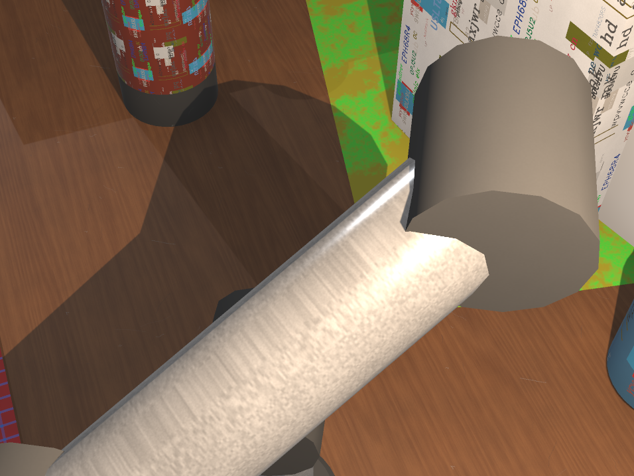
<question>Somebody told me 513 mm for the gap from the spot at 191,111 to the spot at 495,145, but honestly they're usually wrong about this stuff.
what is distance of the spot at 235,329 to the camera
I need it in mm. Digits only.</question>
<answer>312</answer>
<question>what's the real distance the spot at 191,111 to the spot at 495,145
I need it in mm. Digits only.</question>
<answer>581</answer>
